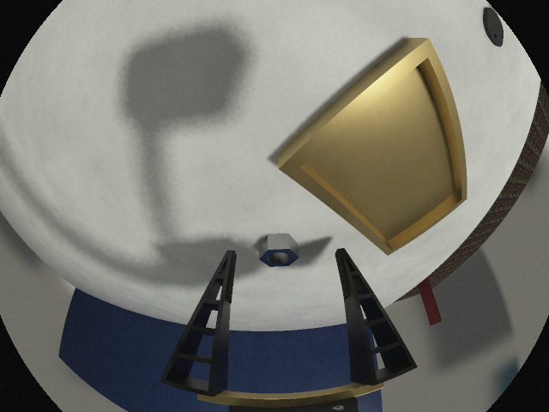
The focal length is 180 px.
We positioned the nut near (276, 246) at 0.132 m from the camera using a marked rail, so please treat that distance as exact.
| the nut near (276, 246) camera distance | 0.132 m |
